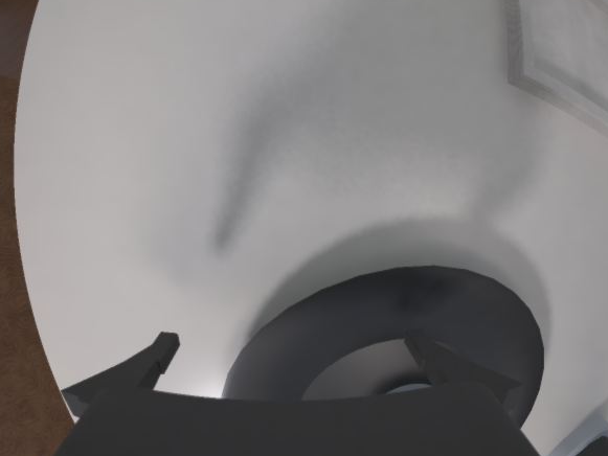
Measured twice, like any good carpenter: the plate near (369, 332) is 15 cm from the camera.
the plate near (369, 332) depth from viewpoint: 15 cm.
